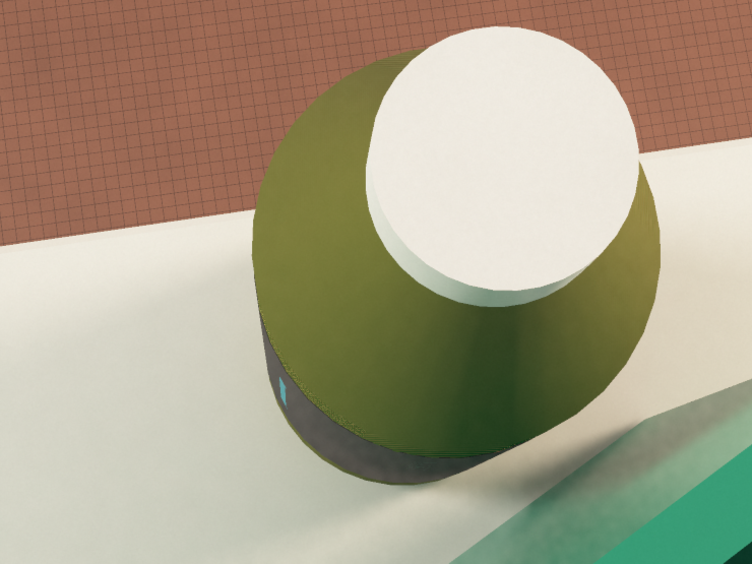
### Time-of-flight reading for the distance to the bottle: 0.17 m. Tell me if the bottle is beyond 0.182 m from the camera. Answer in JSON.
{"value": false}

